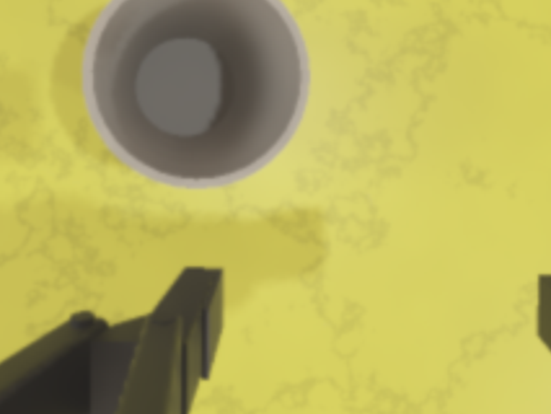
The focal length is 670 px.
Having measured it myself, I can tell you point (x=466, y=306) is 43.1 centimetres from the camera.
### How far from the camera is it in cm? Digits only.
43.1

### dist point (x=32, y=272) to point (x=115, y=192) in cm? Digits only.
6.1

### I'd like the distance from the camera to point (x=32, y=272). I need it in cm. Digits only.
38.1

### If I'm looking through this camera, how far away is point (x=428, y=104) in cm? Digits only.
40.9

